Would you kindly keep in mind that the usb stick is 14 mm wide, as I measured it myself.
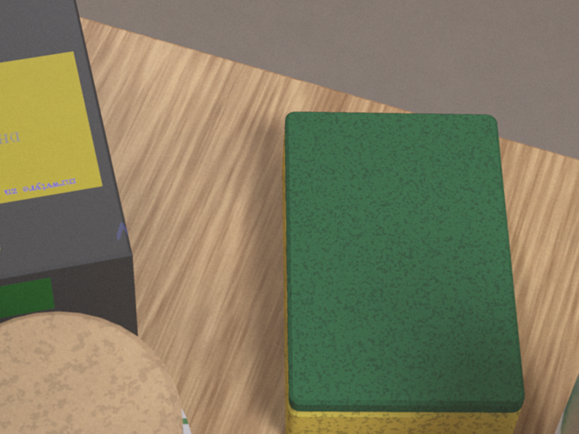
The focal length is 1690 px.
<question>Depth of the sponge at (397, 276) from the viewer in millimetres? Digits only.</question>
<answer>476</answer>
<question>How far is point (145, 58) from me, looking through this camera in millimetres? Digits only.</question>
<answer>550</answer>
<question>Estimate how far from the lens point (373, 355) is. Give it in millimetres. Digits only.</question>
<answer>461</answer>
